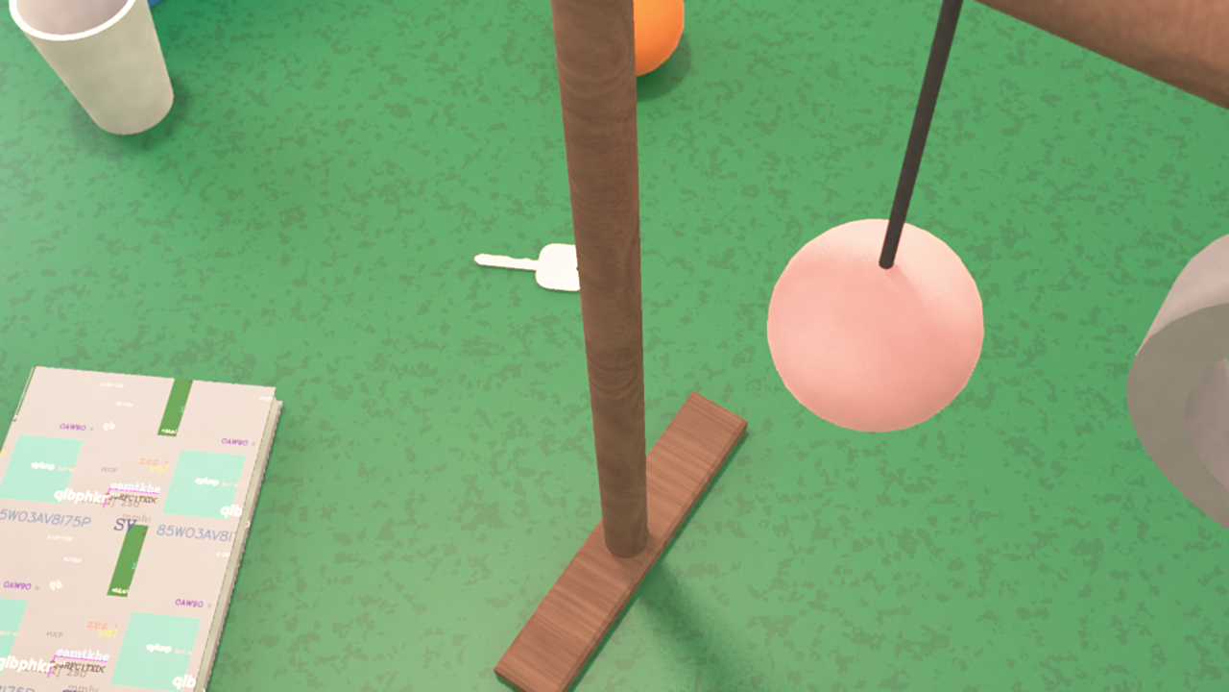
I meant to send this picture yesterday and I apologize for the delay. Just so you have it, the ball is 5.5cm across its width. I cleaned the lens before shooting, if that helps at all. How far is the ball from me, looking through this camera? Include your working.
True size = 5.5 cm (your figure)
Edge pixels: (799, 401), (951, 250)
Size in pixels = √((951 − 799)² + (401 − 250)²) = 214 px
Focal length ≈ 1360 px
Depth = focal length × true size / size in pixels = 1360 × 5.5 / 214 = 35.0 cm
